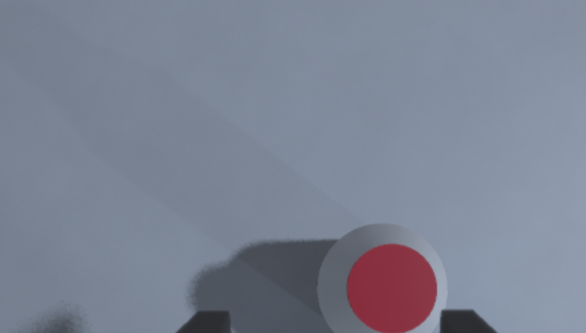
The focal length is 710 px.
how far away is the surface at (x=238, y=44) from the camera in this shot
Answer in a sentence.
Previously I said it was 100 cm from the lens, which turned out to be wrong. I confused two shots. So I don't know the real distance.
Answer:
I'd say 38.5 cm.
